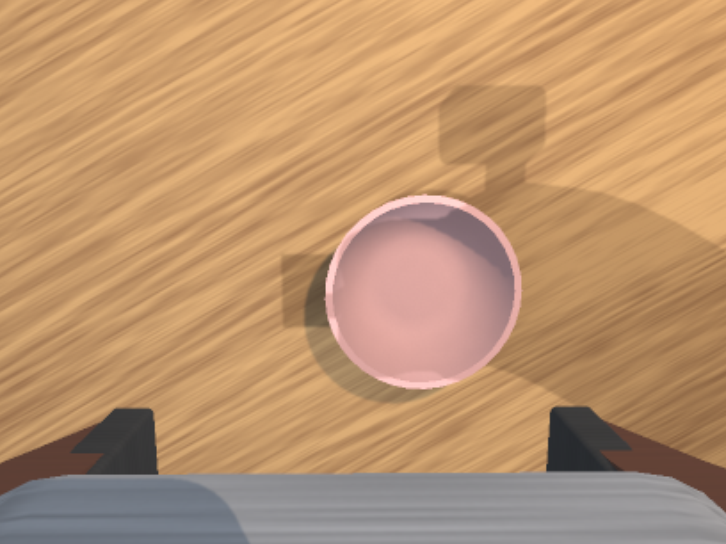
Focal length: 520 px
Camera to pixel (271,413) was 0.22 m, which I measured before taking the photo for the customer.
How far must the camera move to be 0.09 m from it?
That comes to 0.13 m.
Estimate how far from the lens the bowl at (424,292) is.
0.212 m.
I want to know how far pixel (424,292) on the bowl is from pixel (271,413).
I get 0.082 m.
